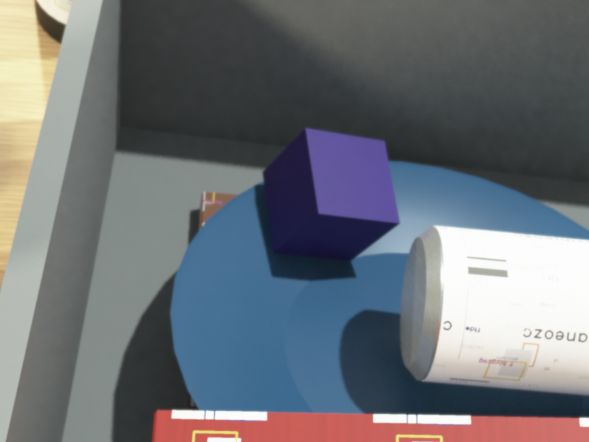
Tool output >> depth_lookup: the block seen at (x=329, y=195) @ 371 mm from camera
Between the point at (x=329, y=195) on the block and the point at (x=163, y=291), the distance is 84 mm.
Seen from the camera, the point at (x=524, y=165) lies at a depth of 470 mm.
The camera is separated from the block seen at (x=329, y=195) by 371 mm.
